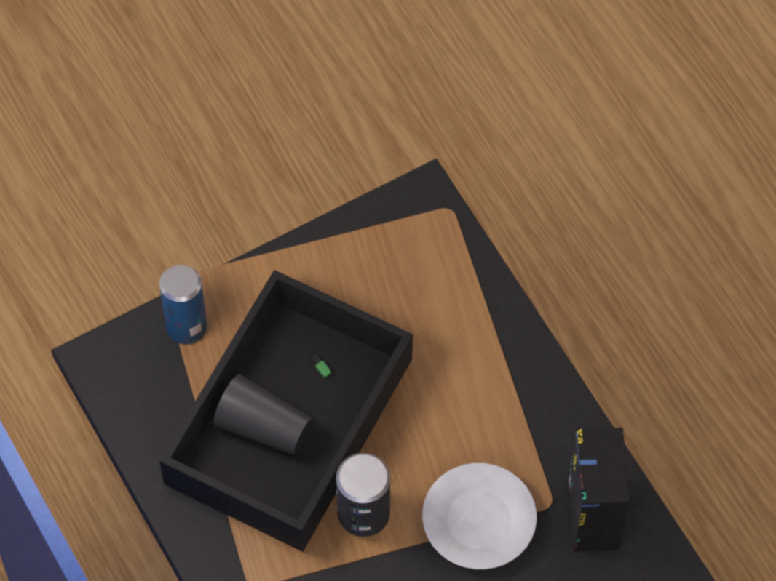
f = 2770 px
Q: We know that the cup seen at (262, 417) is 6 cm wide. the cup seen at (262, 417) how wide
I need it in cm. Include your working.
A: Actual size ≈ 6.0 cm (your figure)
No estimate is needed, so the answer is 6.0 cm.
